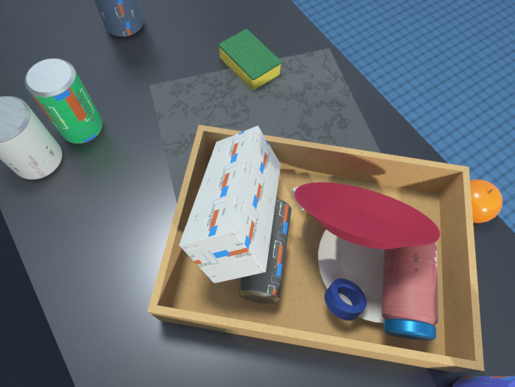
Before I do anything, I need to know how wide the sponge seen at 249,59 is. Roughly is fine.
7 cm
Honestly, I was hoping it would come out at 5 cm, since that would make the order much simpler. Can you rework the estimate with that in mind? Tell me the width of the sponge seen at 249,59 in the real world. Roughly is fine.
7 cm
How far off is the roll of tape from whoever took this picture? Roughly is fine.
51 cm
